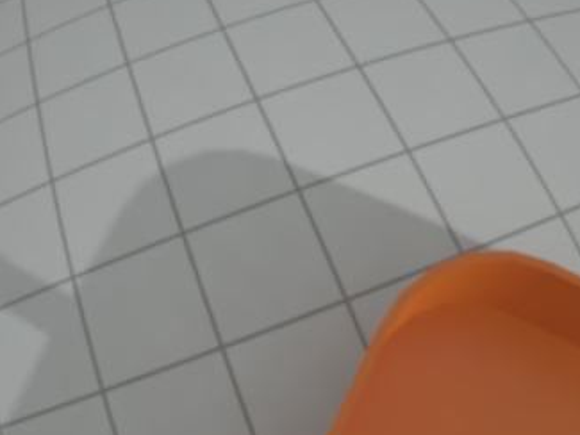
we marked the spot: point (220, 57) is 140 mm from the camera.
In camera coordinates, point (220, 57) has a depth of 140 mm.
